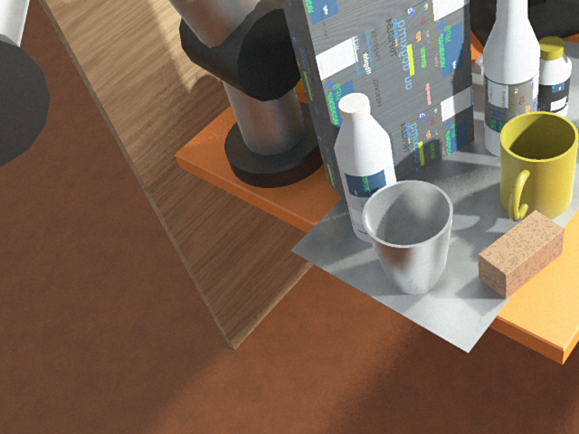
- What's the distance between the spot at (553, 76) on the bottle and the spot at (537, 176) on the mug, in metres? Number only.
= 0.166
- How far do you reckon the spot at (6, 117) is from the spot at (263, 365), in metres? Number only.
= 1.058
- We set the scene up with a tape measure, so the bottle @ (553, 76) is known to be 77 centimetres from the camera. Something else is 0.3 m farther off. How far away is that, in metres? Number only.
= 1.07
